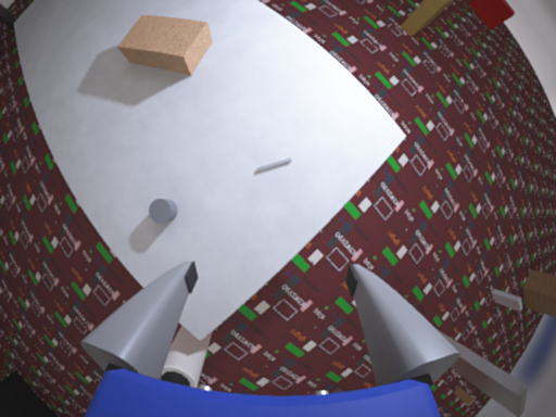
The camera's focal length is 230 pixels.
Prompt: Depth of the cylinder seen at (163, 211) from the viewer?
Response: 33.3 cm

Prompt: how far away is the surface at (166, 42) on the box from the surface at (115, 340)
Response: 43.9 cm

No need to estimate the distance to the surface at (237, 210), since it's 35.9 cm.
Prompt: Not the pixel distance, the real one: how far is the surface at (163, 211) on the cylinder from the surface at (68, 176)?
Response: 25.3 cm

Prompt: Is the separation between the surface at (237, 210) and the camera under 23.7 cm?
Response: no

